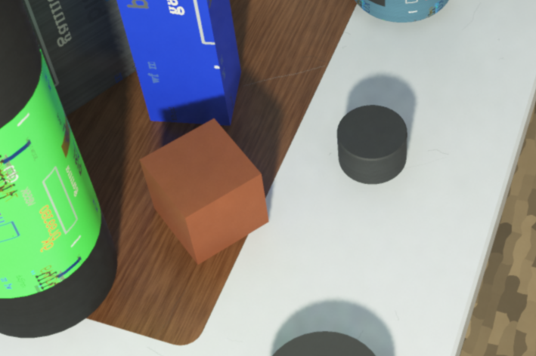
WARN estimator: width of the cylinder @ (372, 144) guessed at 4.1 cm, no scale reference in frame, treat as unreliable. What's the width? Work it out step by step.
Depth ≈ 58.5 cm
Edge pixels: (337, 144), (407, 144)
Size in the image = 407 − 337 = 70 px
Focal length ≈ 1130 px
Actual size = depth × size in the image ÷ focal length = 58.5 × 70 ÷ 1130 = 3.6 cm
